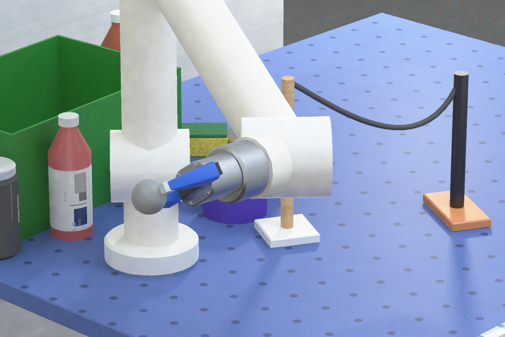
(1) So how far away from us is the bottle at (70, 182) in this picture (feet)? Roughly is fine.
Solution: Around 12 feet
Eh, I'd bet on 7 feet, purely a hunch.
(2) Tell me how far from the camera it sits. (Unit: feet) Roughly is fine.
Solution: Around 12 feet
